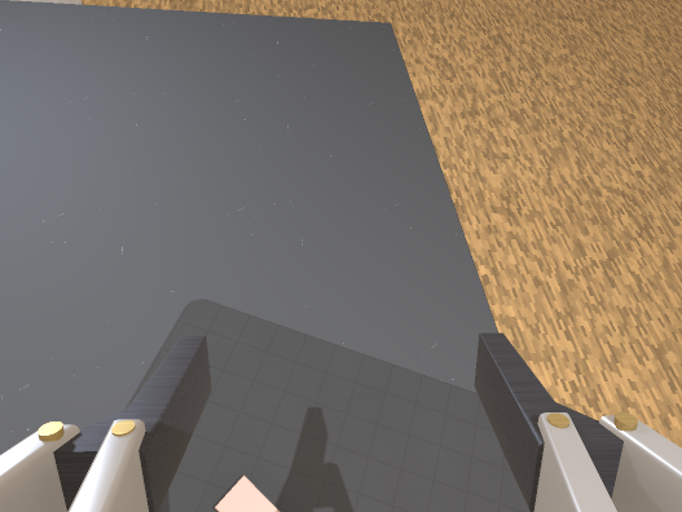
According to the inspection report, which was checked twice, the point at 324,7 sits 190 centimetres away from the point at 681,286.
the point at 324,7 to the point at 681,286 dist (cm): 190
